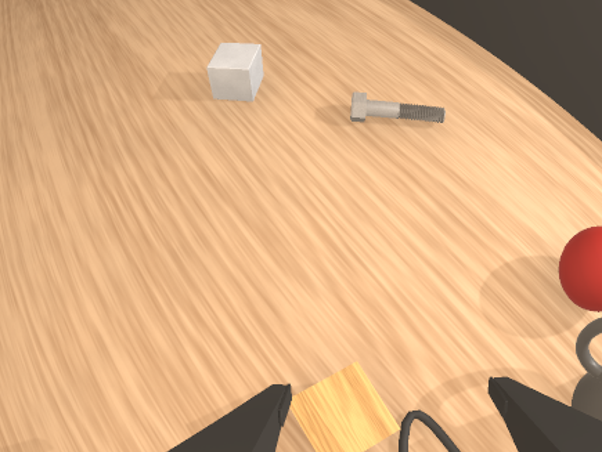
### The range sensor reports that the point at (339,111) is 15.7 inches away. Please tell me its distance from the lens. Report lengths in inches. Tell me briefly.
Depth: 15.7 inches.

